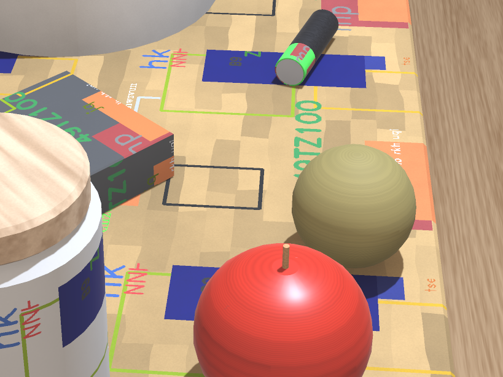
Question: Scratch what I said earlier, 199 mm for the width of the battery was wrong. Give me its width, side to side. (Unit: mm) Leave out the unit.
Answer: 18

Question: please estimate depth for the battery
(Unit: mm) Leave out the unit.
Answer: 739

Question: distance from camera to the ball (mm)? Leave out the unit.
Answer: 561

